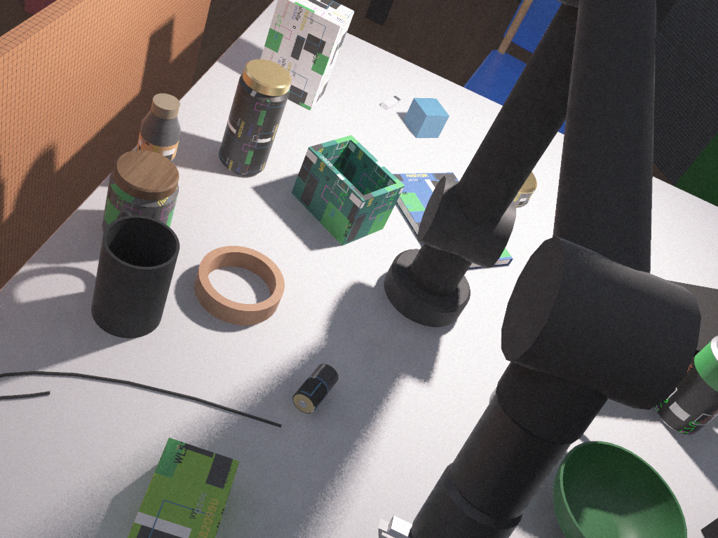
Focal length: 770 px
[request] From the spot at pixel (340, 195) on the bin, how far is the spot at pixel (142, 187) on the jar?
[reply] 255 mm.
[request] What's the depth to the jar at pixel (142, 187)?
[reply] 781 mm.
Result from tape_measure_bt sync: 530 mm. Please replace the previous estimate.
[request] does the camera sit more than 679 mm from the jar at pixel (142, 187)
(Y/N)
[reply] N.
